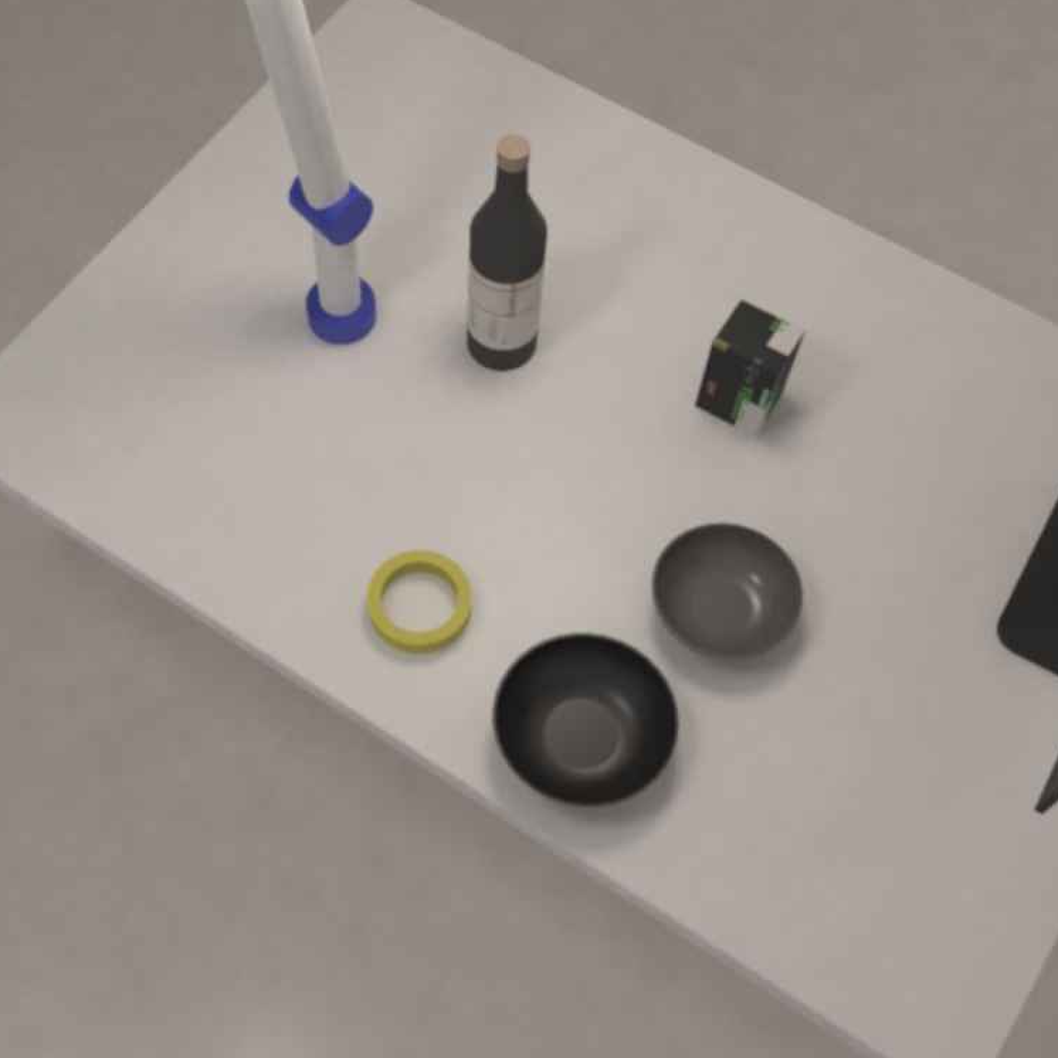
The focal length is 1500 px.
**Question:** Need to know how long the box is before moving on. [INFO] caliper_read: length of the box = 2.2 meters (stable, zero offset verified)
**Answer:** I think there's been a mix-up: it looks like 0.12 meters, not 2.2 meters.

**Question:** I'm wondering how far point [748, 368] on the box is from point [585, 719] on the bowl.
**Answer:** 0.39 meters

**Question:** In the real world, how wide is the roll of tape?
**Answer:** 0.1 meters

